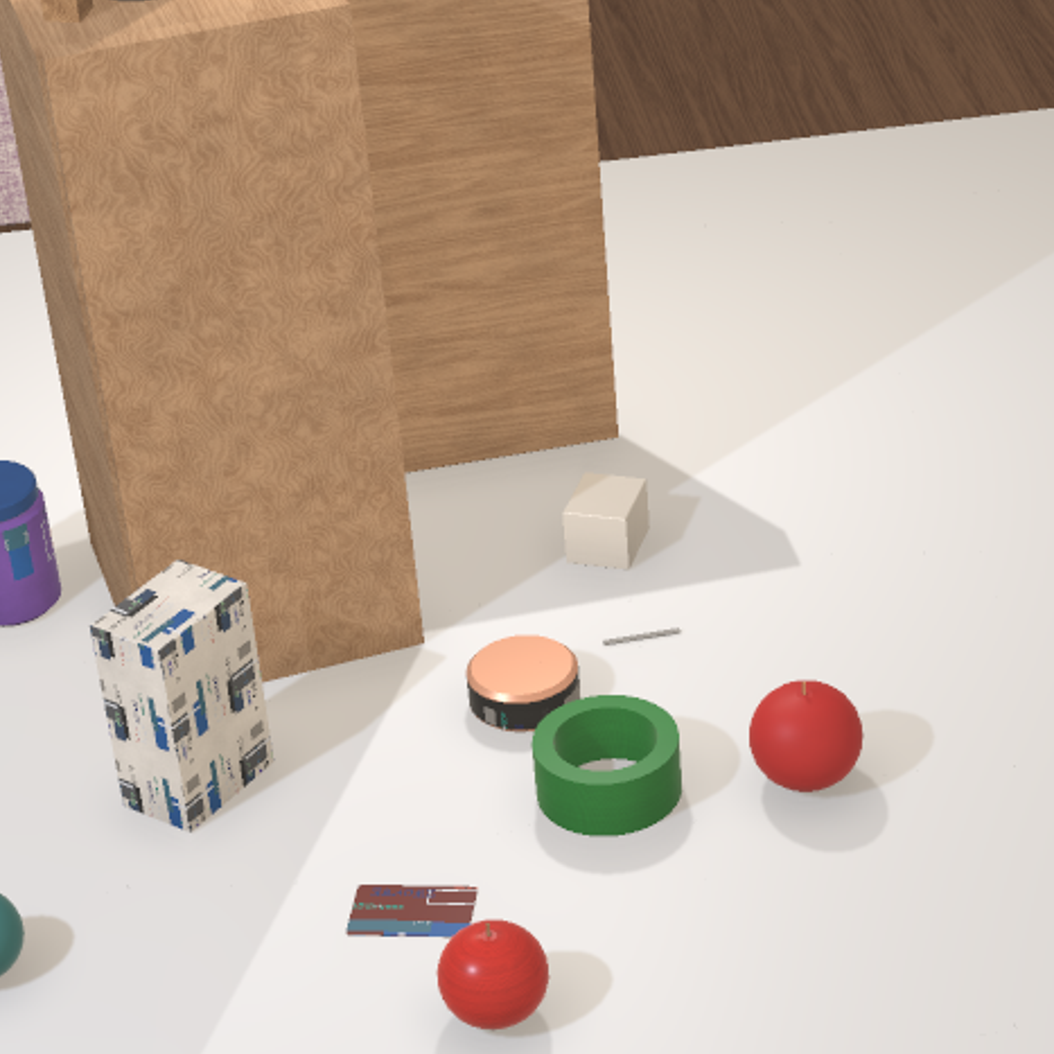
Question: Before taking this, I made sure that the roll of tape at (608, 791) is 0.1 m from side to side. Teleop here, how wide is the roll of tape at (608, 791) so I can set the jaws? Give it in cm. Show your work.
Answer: True size: about 10.0 cm (as stated)
Answer: 10.0 cm
